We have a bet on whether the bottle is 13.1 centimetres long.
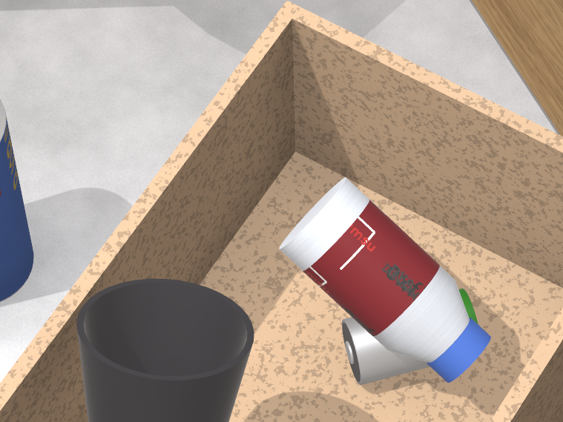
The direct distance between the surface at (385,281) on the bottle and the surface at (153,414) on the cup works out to 15.3 centimetres.
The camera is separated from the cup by 109.6 centimetres.
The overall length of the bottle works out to 10.4 centimetres.
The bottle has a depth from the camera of 119.8 centimetres.
